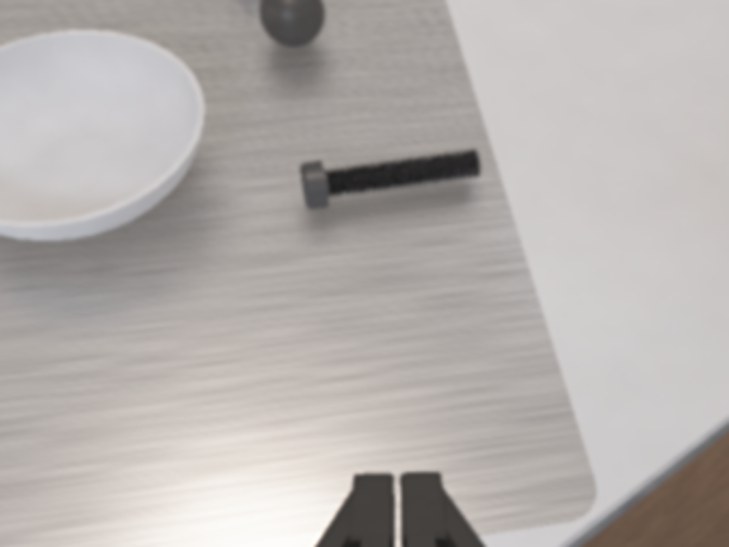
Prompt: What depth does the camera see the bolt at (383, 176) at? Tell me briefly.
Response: The bolt at (383, 176) sits 423 millimeters from the camera.

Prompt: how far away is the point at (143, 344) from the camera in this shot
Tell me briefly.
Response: The point at (143, 344) has a depth from the camera of 385 millimeters.

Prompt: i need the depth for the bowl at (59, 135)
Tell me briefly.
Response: Measured from the camera, the bowl at (59, 135) is 458 millimeters away.

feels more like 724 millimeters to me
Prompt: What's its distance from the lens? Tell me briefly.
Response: The z-distance from the camera to the bowl at (59, 135) is 458 millimeters.

